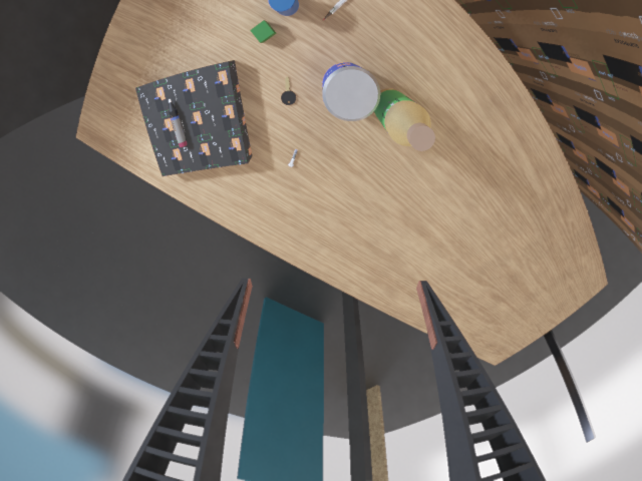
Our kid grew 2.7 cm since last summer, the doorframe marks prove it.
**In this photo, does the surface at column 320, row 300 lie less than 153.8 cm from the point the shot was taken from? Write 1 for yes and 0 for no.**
0

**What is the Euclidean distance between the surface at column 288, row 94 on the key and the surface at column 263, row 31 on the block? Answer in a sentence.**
That's roughly 11.4 cm.

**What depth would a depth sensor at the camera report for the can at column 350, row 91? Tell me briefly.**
Looks like 32.6 cm.

